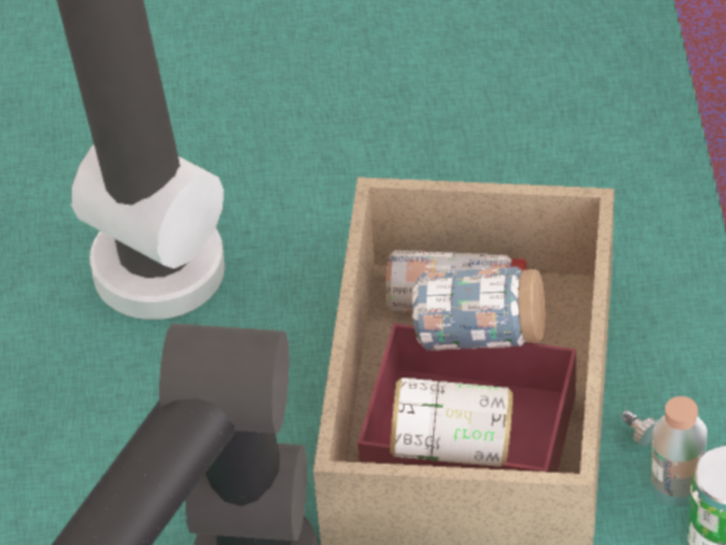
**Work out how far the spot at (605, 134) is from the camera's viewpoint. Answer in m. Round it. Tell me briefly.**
Close to 3.1 metres.

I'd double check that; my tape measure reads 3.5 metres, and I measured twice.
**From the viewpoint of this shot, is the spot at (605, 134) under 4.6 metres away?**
yes

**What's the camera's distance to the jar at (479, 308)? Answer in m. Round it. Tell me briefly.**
3.1 metres from the camera.

